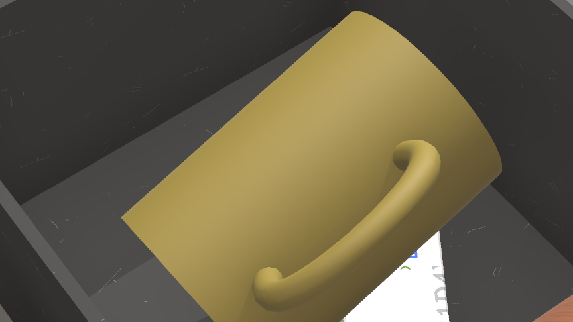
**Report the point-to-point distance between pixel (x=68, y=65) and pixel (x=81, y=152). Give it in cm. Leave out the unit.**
5.8

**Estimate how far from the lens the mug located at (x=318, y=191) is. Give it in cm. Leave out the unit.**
41.1

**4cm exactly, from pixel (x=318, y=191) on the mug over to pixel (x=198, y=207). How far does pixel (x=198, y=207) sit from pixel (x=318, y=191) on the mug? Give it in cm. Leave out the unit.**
4

